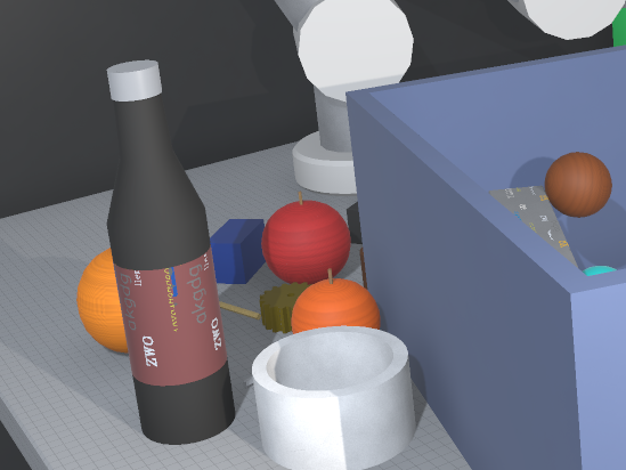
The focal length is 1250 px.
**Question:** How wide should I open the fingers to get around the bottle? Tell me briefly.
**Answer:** Close to 5.8 cm.

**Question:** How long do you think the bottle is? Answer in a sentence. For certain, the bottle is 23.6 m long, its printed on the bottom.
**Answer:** 23.6 m can't be right. It looks like about 23.6 cm.

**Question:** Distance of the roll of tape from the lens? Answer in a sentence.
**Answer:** It's 70.1 cm away.

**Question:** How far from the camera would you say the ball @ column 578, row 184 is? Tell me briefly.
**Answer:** Around 79.5 cm.

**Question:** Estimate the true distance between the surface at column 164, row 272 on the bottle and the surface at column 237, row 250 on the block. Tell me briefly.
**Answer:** About 25.9 cm.

